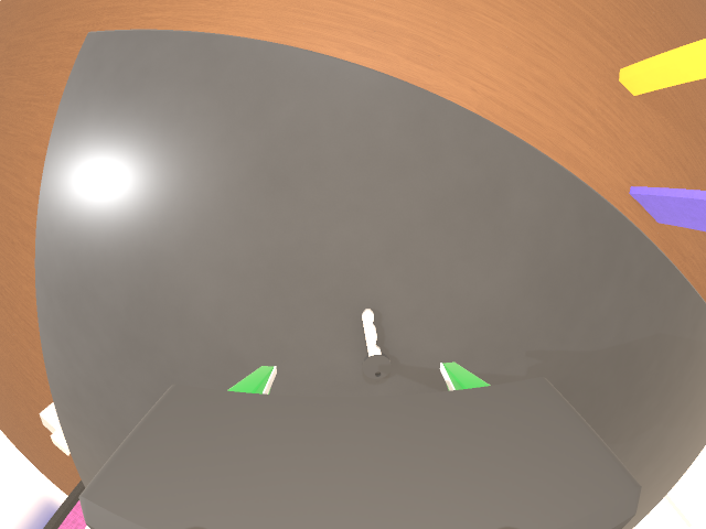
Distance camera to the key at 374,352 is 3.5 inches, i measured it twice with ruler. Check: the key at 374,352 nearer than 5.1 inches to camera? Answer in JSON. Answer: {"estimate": true}
